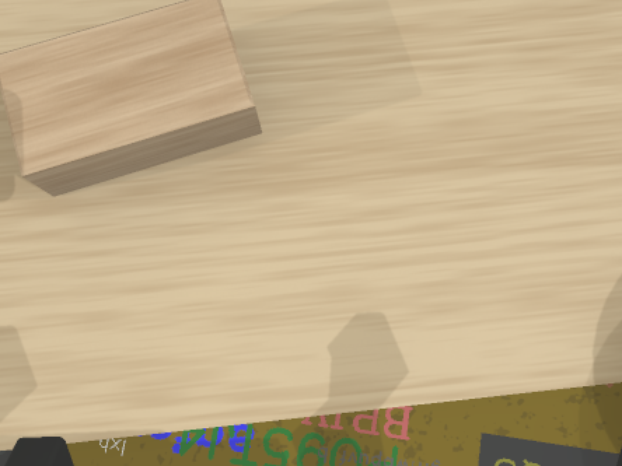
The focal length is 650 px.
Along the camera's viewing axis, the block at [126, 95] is 20.7 cm out.
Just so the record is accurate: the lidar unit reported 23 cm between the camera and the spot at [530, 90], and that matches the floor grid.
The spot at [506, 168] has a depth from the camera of 22.4 cm.
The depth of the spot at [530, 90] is 23 cm.
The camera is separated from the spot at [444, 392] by 20.9 cm.
